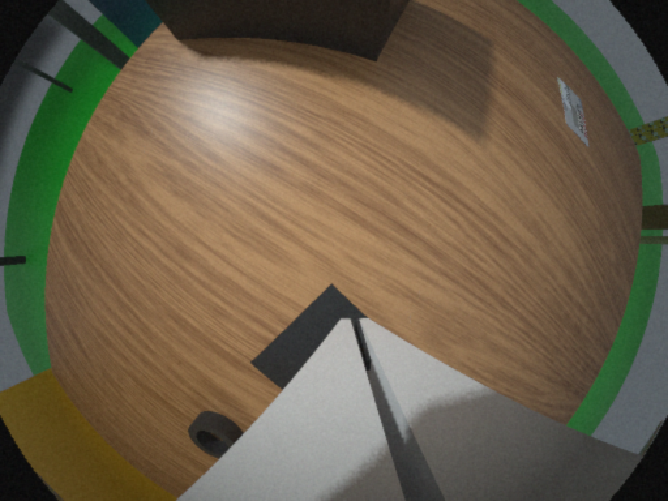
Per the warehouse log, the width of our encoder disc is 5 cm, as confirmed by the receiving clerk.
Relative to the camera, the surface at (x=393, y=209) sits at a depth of 13.9 cm.
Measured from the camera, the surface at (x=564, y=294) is 14.2 cm away.
